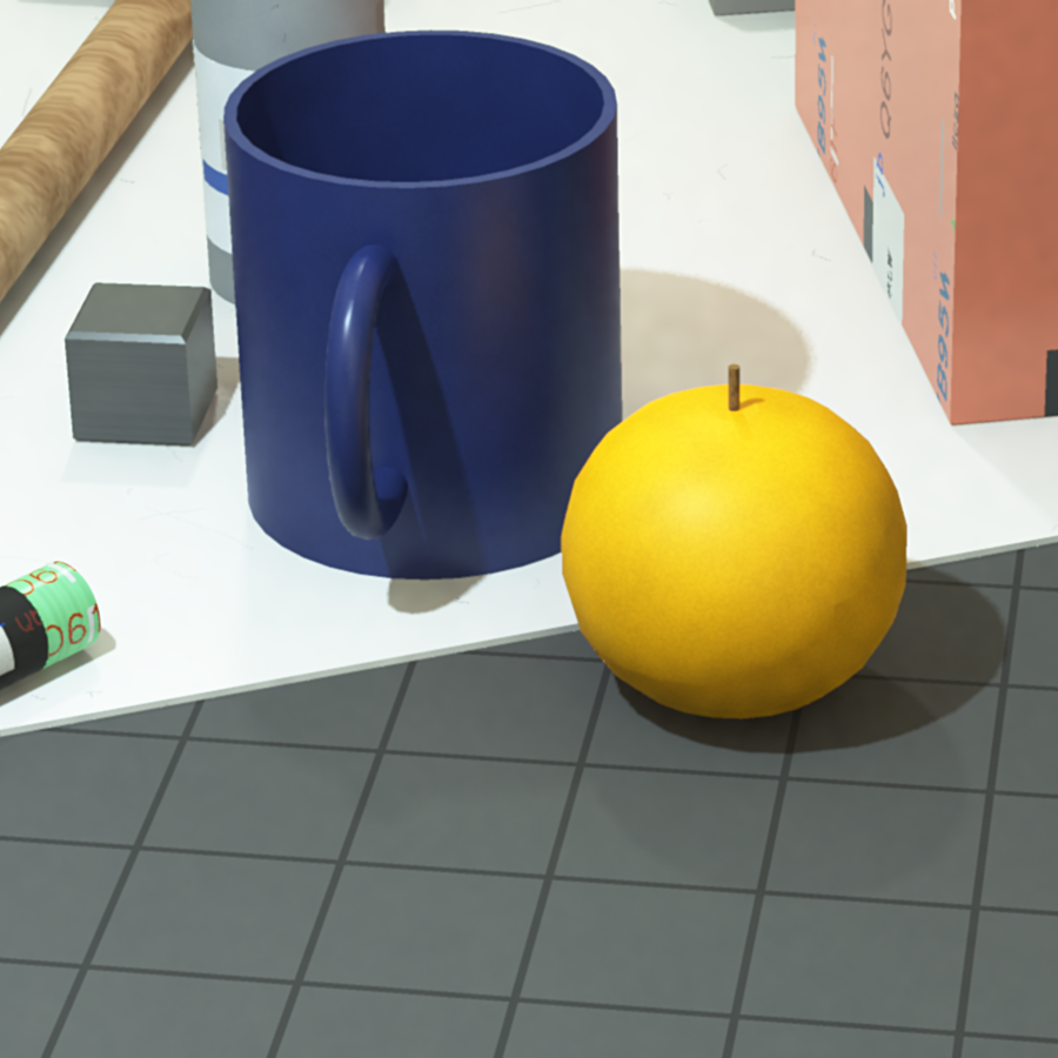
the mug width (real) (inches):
3.5
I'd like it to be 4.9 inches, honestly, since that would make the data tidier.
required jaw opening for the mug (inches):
3.5
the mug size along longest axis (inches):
5.3
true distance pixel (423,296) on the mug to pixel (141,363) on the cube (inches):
4.4
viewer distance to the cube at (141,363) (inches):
41.5
